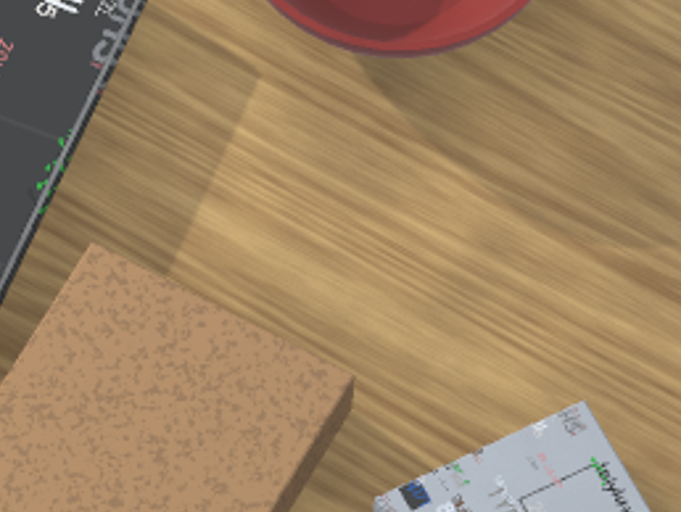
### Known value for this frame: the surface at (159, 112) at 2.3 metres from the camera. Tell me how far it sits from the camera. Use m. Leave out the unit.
2.3

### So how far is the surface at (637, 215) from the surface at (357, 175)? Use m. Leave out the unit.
0.09

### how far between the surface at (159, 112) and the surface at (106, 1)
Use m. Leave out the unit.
0.04

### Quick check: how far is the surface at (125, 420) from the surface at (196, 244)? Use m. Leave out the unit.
0.09

